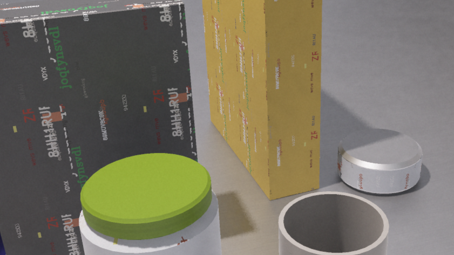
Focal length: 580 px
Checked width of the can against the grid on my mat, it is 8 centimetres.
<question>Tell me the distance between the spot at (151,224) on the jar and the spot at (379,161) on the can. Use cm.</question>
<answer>28.8 centimetres</answer>
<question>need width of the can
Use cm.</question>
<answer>8 centimetres</answer>
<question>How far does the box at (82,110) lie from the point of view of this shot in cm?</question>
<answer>Depth: 42.5 centimetres.</answer>
